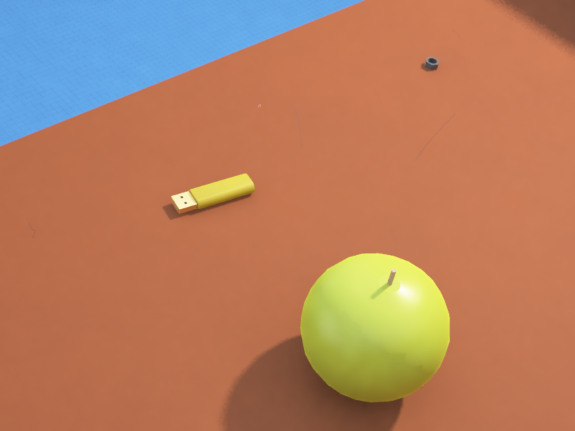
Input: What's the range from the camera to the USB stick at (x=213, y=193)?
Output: 0.555 meters
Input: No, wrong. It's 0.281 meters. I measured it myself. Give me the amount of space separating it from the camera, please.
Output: 0.281 meters
